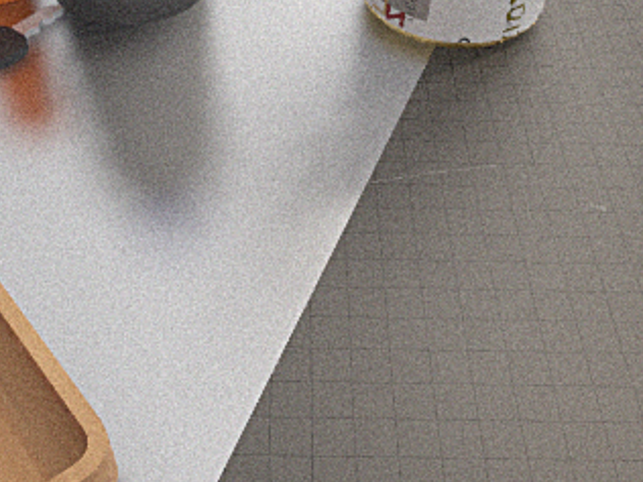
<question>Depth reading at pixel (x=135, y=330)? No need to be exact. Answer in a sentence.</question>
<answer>The scene depth at pixel (x=135, y=330) is 8 in.</answer>
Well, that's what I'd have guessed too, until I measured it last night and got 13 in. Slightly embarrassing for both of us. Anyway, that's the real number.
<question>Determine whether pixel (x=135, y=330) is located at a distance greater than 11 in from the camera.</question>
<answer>yes</answer>
